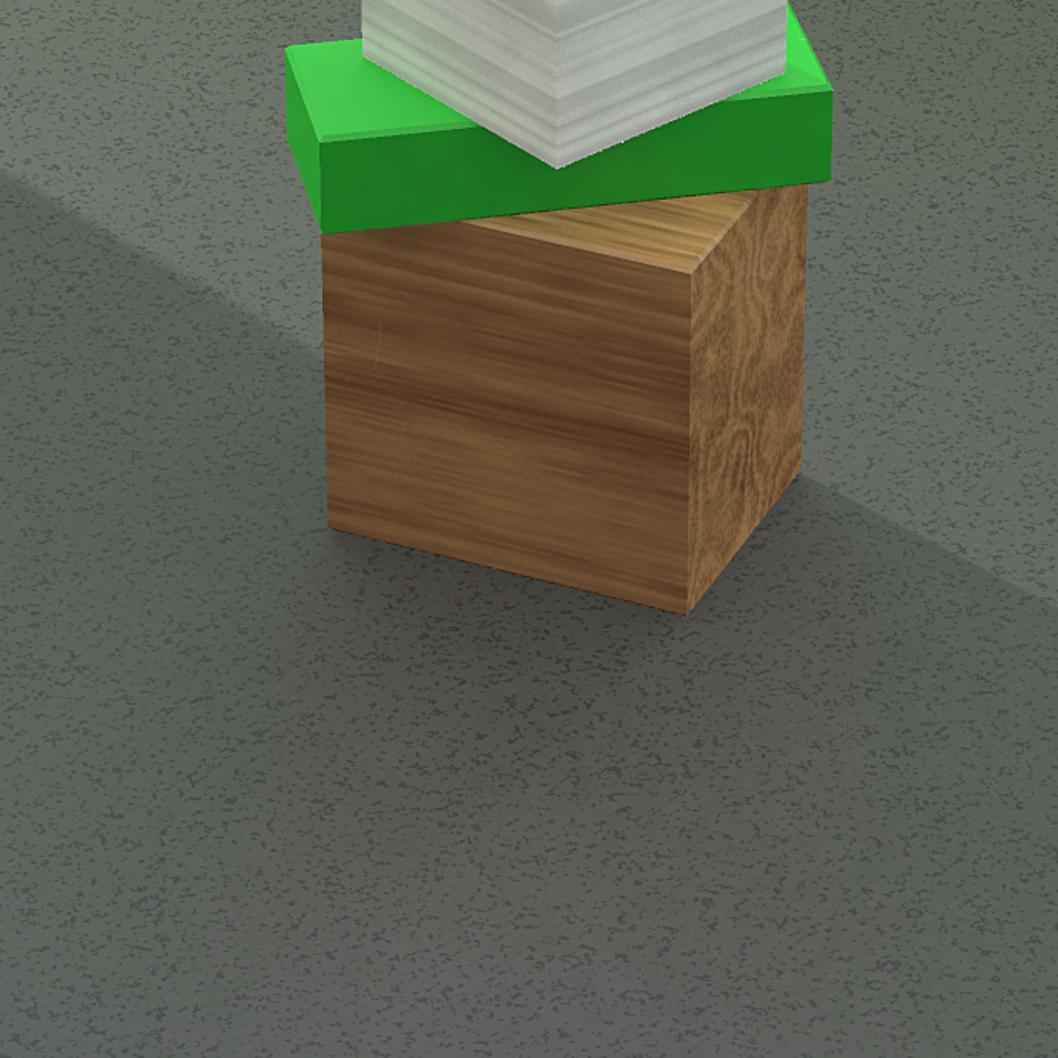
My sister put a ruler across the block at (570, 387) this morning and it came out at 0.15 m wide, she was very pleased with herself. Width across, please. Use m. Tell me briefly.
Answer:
0.15 m
